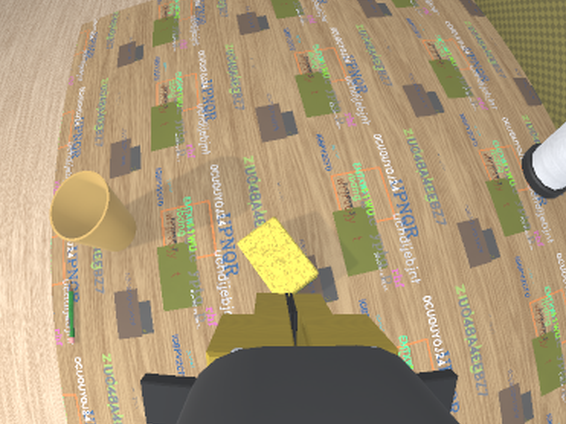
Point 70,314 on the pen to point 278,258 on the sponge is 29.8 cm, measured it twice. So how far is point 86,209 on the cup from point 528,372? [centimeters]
63.2 cm

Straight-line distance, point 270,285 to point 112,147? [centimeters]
33.4 cm

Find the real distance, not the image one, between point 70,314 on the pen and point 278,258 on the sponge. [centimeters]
29.8 cm

